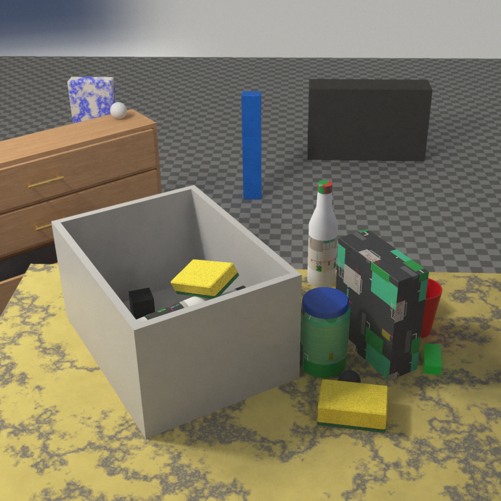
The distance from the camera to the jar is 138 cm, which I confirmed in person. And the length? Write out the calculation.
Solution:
Distance from the camera = 138.0 cm (from the question)
Endpoints: (323, 378), (326, 287)
Size in pixels = √((326 - 323)² + (378 - 287)²) = 91 px
Focal length ≈ 780 px
Actual size = distance from the camera · size in pixels / focal length = 138.0 · 91 / 780 = 16.1 cm
